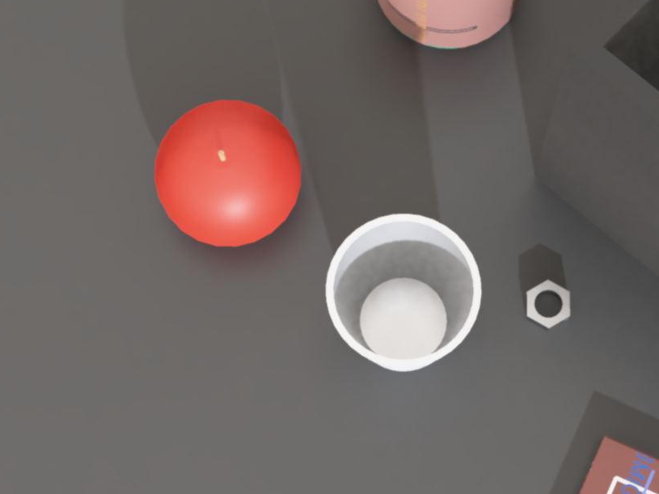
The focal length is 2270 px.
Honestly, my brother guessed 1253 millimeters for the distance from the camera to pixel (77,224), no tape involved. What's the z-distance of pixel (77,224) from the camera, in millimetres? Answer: 1056 millimeters.
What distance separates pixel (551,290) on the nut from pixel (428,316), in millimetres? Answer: 57 millimeters.
